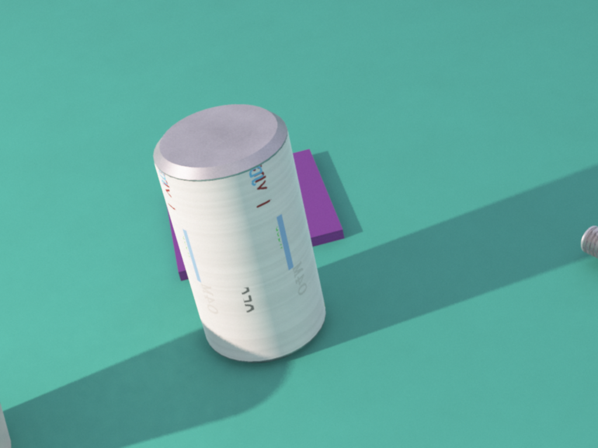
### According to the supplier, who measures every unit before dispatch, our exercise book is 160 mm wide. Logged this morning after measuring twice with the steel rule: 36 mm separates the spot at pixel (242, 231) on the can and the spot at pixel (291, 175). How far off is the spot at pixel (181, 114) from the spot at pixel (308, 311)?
292 mm

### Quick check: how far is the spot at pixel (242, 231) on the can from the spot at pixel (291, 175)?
36 mm

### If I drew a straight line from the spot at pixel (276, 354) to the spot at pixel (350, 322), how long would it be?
46 mm

